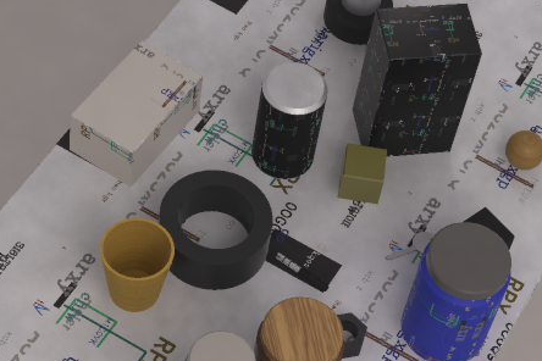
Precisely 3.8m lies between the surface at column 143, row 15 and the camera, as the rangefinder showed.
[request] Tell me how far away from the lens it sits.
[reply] The stated value is 3.8m.
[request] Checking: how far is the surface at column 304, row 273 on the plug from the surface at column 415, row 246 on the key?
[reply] I get 0.17m.
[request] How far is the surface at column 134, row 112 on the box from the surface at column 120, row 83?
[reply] It comes to 0.05m.
